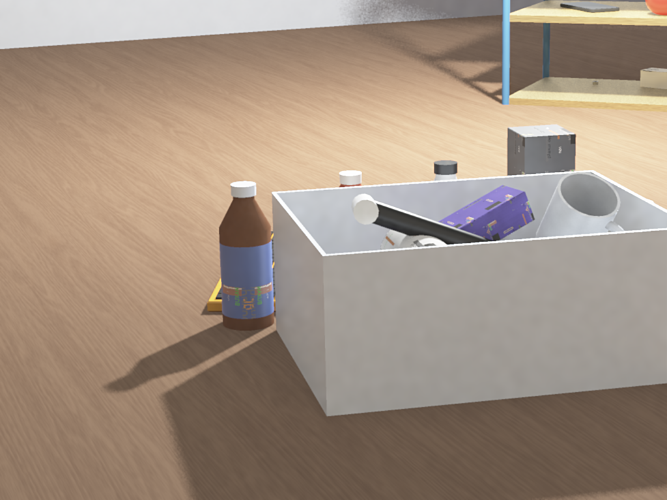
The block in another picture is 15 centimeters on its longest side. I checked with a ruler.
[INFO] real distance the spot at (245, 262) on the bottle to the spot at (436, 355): 34 centimeters
